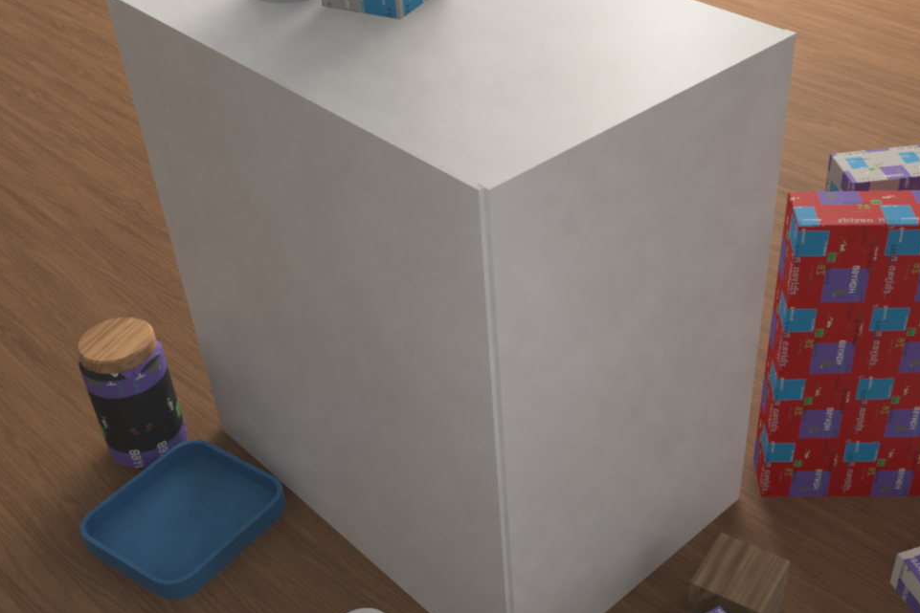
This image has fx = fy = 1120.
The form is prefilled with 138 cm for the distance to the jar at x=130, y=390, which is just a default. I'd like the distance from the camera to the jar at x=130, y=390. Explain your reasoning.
Real size ~ 7.0 cm
Edge pixels: (93, 404), (170, 379)
Size in pixels = sqrt((170 - 93)**2 + (404 - 379)**2) = 81 px
Distance from the camera = focal length * real size / size in pixels = 1120 * 7.0 / 81 = 96.8 cm
